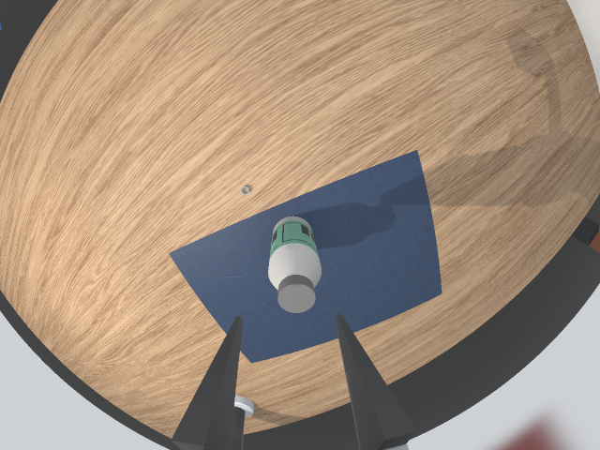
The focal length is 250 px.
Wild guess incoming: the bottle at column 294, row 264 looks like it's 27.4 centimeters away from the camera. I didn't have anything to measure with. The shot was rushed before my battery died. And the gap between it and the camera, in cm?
20.7 centimeters

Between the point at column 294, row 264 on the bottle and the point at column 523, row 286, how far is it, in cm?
54.8 centimeters

